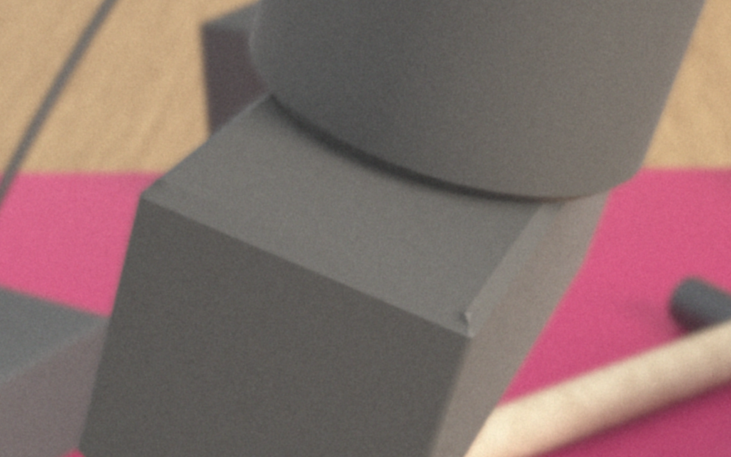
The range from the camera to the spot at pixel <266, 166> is 26.9 cm.
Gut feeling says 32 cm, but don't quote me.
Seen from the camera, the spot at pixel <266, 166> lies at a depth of 26.9 cm.
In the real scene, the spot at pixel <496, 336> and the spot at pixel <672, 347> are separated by 62.1 cm, point to point.
